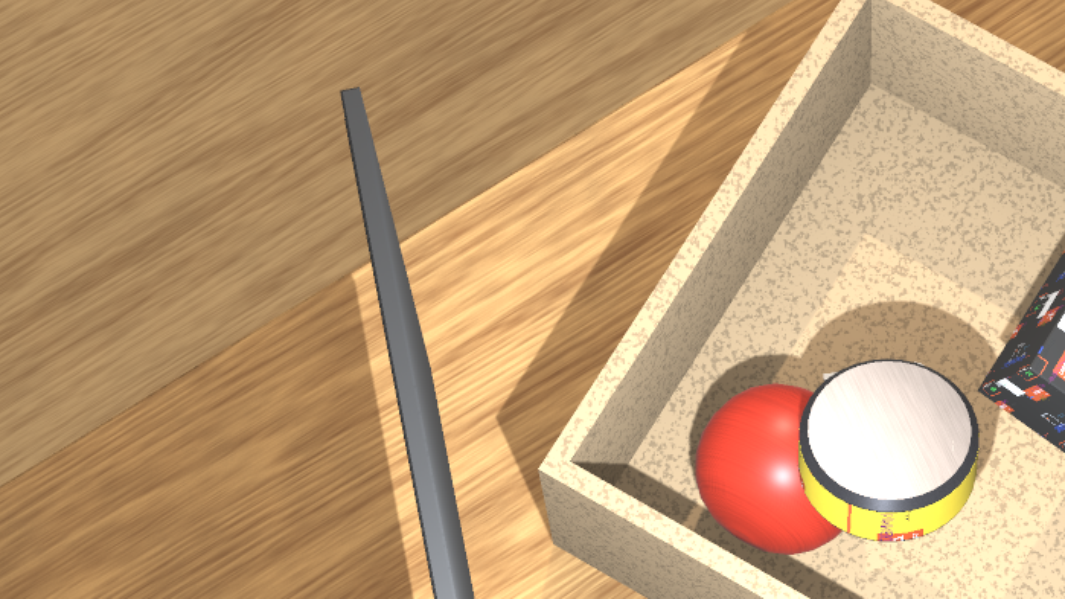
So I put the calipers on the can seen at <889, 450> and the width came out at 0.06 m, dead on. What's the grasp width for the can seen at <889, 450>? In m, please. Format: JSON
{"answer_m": 0.06}
